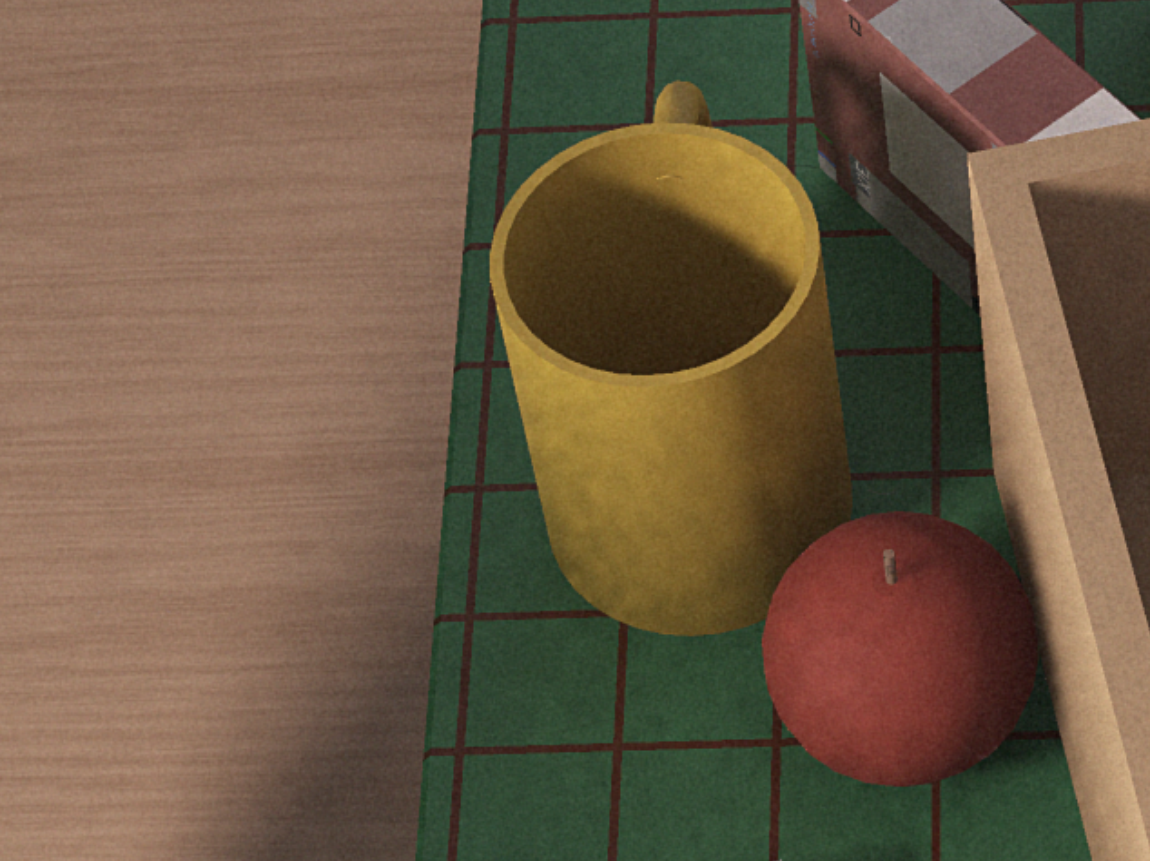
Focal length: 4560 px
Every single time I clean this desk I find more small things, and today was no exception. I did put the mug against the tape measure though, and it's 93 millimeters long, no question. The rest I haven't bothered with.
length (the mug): 93 millimeters
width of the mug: 54 millimeters
